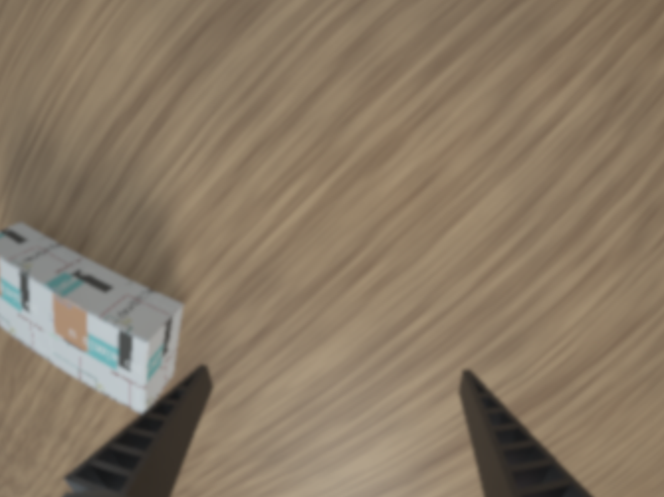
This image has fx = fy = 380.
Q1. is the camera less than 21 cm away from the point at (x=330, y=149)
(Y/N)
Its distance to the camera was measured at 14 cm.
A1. Y

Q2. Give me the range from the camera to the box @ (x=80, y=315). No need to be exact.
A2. 14 cm

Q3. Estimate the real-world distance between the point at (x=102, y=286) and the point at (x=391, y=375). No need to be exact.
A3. 14 cm

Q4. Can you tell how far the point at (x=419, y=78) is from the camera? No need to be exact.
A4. 13 cm

